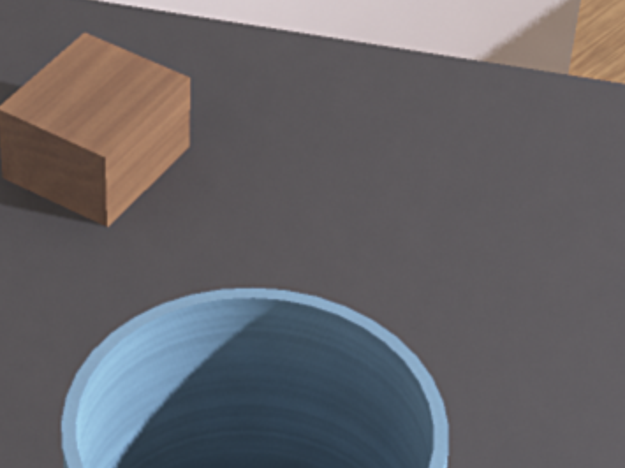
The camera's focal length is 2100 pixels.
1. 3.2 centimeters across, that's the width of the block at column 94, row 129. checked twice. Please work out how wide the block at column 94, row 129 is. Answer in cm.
3.2 centimeters
